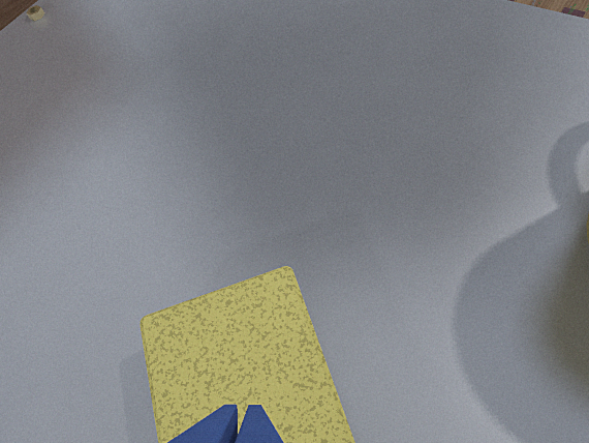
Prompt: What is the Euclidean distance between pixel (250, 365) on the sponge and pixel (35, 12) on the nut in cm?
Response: 31.5

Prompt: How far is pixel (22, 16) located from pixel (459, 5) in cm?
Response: 29.9

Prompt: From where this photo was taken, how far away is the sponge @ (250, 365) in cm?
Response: 18.6

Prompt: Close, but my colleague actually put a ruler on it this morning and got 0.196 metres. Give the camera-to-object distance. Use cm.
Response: 19.6

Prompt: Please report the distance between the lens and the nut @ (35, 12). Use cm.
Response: 38.9

